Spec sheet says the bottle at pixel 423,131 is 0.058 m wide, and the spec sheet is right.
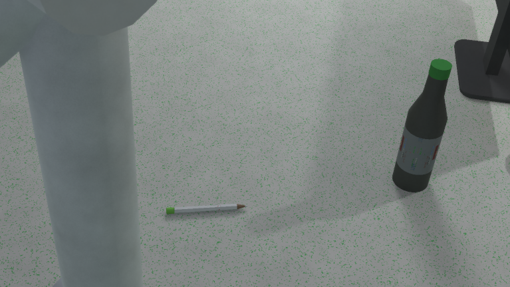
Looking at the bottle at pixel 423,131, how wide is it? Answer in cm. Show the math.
Real span ≈ 5.8 cm (given)
There's nothing to calculate: the width is 5.8 cm.
